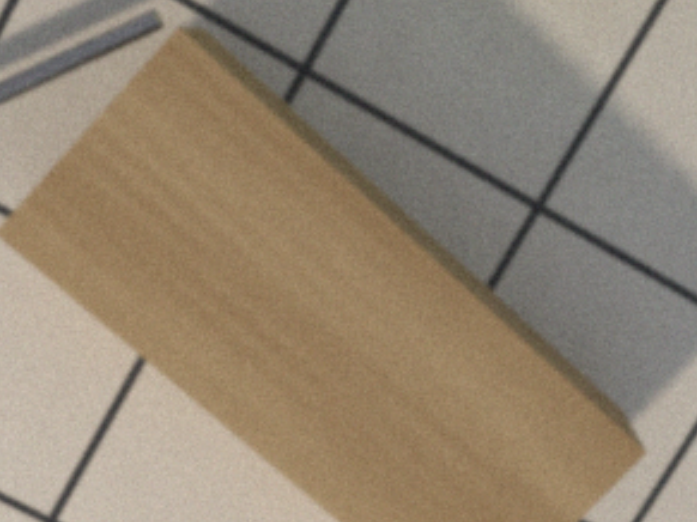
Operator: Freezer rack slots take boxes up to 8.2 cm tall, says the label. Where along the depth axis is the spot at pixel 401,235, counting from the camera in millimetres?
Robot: 181 millimetres or so.
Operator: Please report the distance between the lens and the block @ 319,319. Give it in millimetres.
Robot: Estimated at 184 millimetres.
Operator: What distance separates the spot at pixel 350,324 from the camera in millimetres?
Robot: I'd estimate 184 millimetres.
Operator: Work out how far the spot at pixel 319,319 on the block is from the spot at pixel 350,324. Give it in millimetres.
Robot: Close to 5 millimetres.
